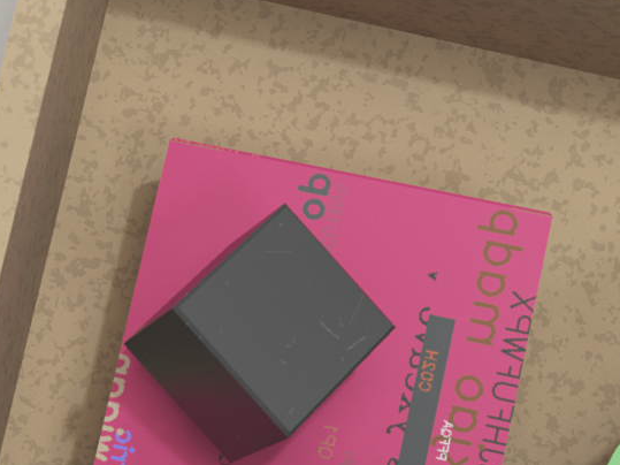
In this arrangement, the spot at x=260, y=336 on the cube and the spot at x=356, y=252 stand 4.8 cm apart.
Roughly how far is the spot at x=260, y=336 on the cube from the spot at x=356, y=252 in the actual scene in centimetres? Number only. 4.8
